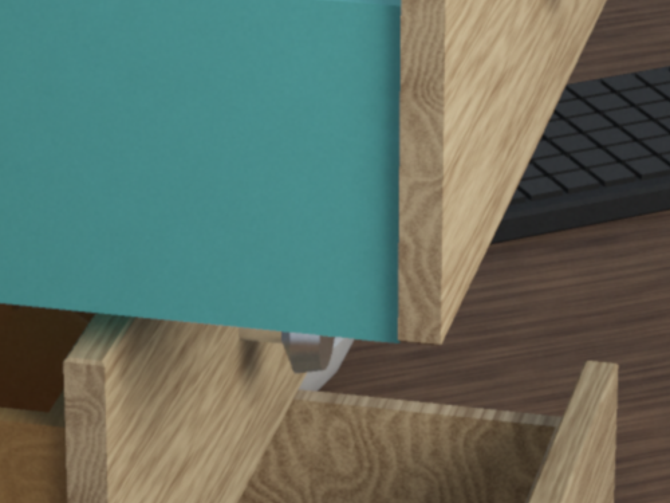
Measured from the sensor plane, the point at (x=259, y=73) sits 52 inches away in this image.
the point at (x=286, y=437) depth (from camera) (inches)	69.8
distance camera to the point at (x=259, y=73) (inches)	52
